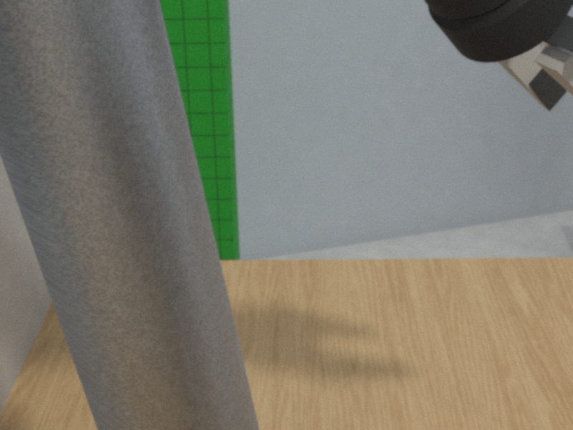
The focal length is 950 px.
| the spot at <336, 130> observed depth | 294.7 centimeters. |
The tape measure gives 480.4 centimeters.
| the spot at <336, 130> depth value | 480.4 centimeters. |
